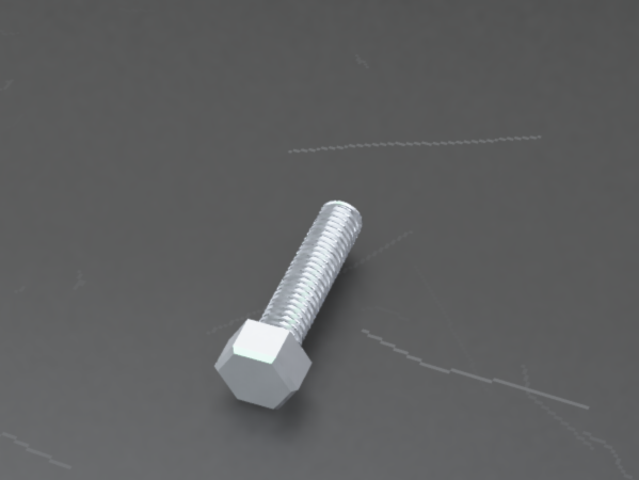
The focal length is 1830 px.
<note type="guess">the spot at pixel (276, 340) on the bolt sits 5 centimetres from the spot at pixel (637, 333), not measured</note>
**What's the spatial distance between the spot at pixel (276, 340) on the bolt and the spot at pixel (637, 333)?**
Measured in 3D, the distance from the spot at pixel (276, 340) on the bolt to the spot at pixel (637, 333) is 6 centimetres.

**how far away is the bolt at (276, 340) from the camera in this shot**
Relative to the camera, the bolt at (276, 340) sits at a depth of 29 centimetres.

